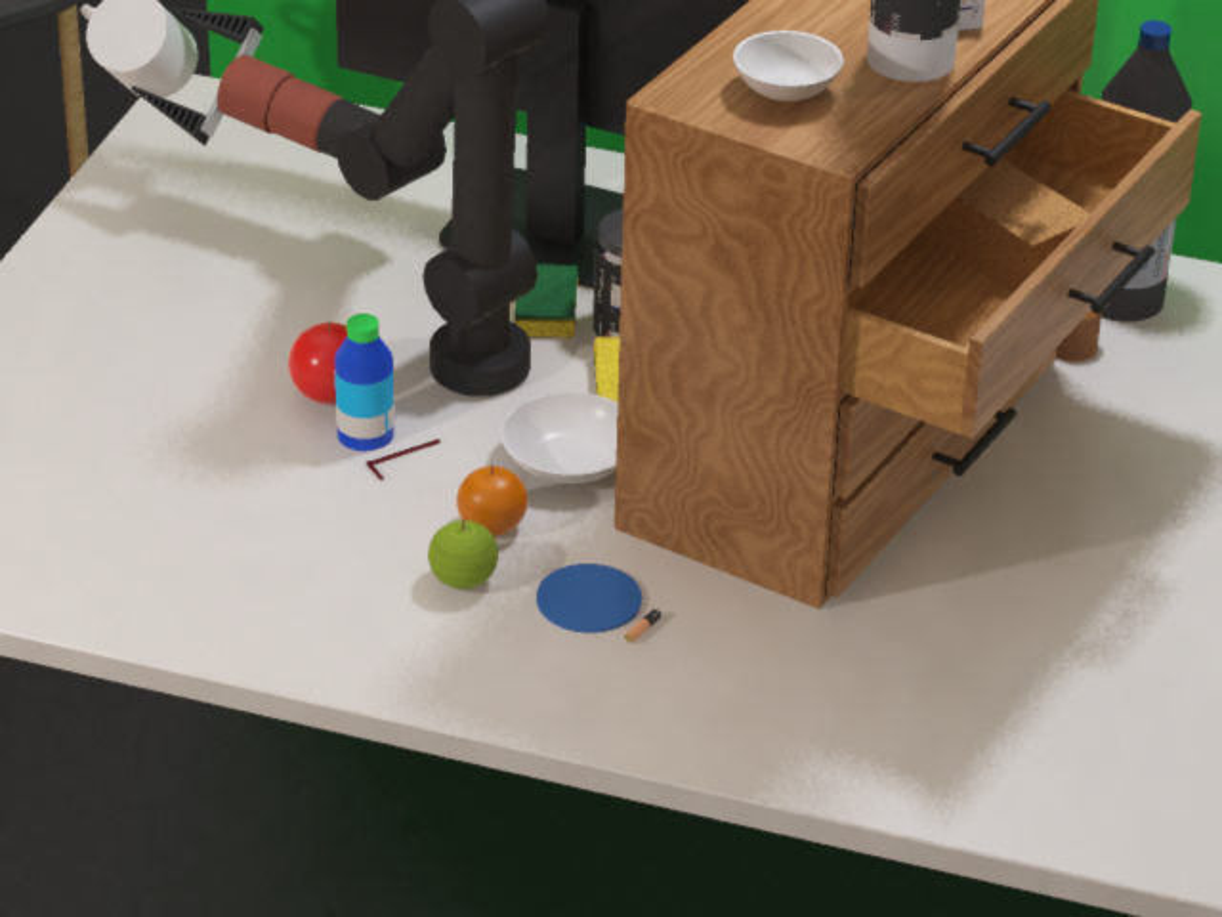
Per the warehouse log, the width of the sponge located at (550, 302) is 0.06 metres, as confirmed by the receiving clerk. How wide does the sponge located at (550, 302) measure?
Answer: 0.06 metres
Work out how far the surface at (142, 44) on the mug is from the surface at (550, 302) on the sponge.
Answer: 0.5 metres
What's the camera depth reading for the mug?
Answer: 3.57 metres
